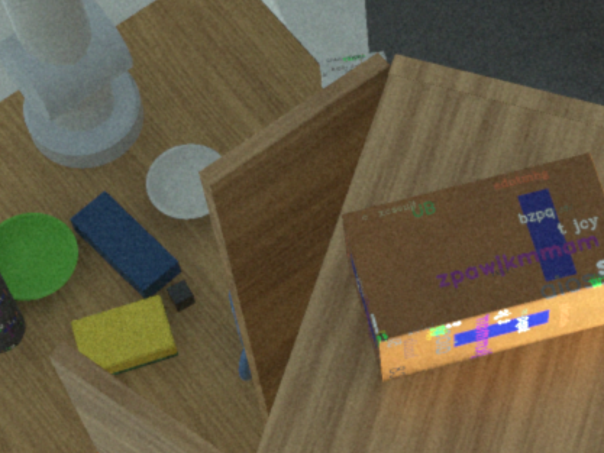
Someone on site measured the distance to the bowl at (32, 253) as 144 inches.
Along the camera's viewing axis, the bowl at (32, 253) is 144 inches out.
